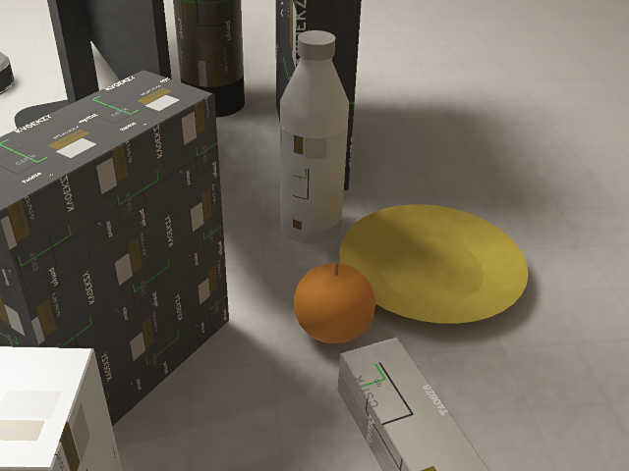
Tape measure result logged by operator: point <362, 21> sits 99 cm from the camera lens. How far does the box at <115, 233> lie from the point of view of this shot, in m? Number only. 0.367
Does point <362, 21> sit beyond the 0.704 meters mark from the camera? yep
